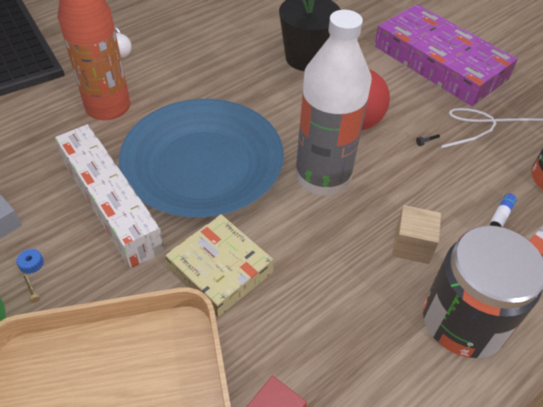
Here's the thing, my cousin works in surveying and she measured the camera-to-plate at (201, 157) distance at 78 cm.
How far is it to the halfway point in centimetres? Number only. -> 39
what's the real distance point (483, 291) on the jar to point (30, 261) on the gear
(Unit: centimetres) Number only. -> 49.2
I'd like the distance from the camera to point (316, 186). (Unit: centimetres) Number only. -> 73.8
